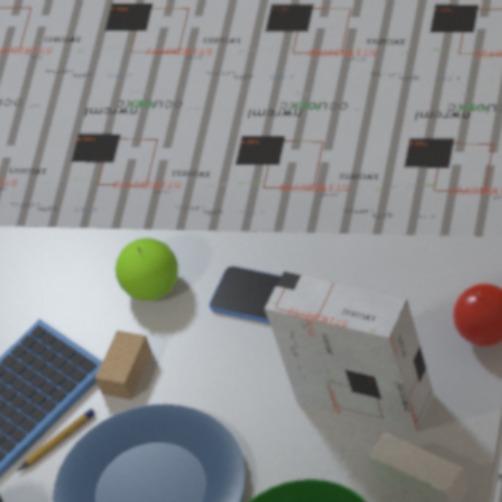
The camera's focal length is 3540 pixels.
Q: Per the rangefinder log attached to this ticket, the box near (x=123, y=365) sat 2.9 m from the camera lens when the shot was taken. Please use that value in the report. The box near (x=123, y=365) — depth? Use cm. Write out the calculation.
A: Depth = 290.0 cm, as given
Answer: 290.0 cm
